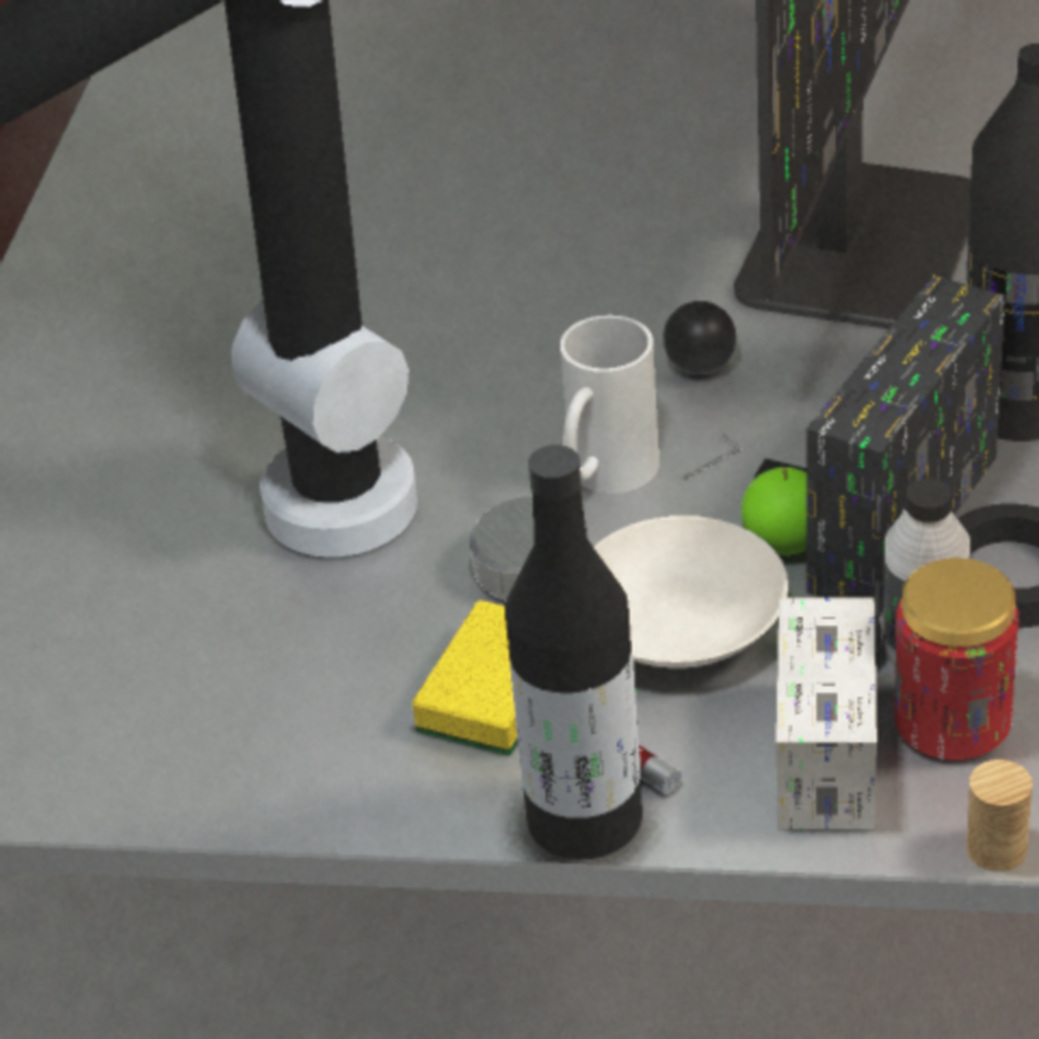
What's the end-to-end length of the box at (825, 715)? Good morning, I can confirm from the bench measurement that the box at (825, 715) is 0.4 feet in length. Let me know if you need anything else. 0.4 feet
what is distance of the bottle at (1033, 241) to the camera 4.9 feet
